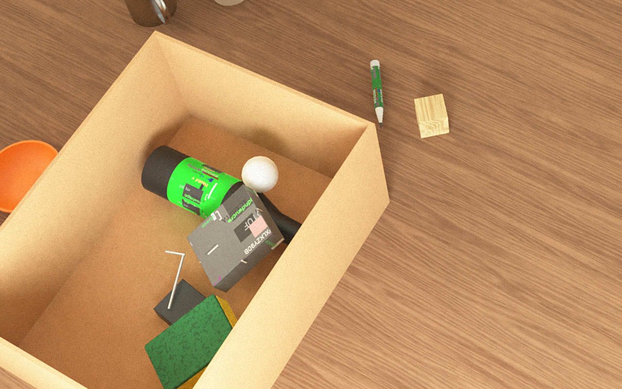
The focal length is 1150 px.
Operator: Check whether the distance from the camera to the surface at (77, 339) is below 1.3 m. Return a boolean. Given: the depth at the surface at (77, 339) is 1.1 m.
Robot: true
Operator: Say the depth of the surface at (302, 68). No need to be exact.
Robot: Depth: 1.2 m.
